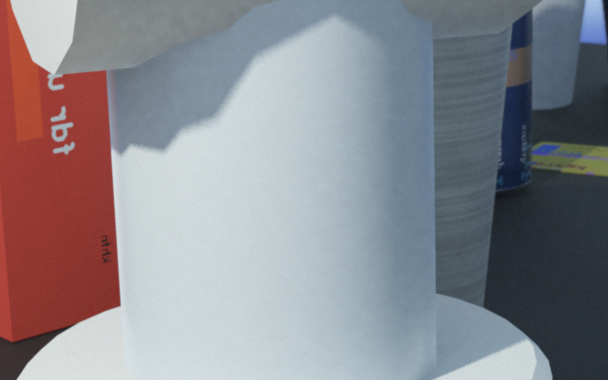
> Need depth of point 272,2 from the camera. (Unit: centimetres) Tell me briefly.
I'd say 35 cm.
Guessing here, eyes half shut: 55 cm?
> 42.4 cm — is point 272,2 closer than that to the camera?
yes
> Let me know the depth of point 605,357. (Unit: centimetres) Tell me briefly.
It's roughly 50.4 cm from the lens.
